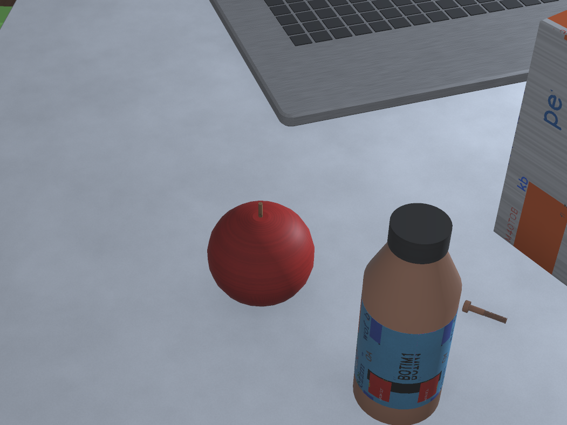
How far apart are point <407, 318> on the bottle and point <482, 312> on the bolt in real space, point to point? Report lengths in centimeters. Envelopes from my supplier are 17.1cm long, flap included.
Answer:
Approx. 13.1cm.
